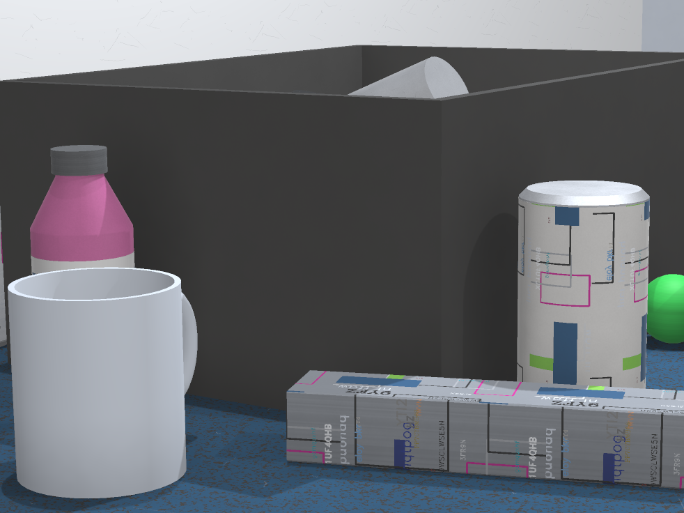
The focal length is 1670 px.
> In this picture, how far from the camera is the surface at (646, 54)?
1169 mm.
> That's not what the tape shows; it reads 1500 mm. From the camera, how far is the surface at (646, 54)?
The stated value is 1500 mm.
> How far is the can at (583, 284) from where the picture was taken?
It's 1062 mm away.
